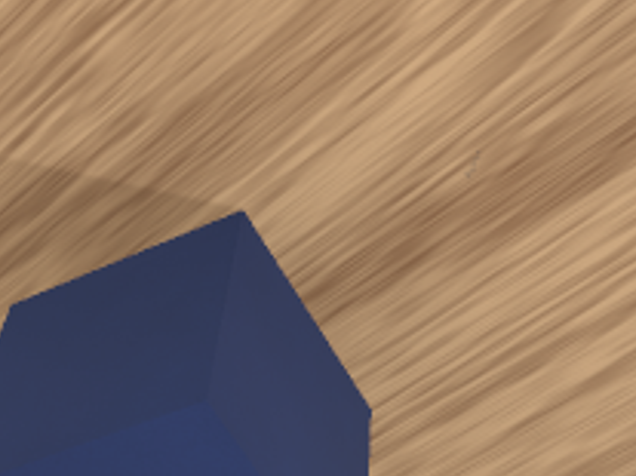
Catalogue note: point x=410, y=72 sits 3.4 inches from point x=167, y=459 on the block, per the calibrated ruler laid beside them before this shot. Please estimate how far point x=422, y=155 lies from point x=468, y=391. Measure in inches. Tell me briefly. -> I get 2.4 inches.
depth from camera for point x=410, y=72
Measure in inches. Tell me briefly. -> The depth is 10.3 inches.
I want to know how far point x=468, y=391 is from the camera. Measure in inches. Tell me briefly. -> The camera is 12.1 inches from point x=468, y=391.
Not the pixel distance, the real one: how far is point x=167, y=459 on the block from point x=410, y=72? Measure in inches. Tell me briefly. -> Based on your figure, 3.4 inches.
